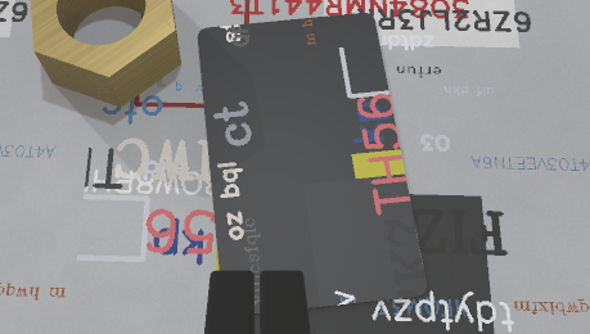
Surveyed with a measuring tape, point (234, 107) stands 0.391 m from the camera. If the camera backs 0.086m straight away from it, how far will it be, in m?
Going by the figure you gave, it's 0.477m.
